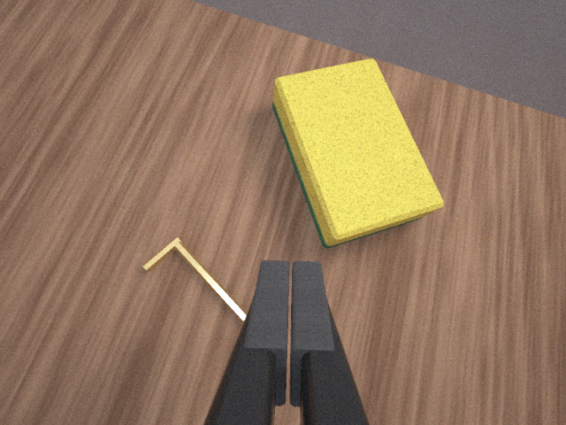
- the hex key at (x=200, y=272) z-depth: 5.9 in
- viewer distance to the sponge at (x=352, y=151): 6.1 in
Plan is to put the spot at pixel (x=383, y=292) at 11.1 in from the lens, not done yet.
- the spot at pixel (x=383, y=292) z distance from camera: 6.3 in
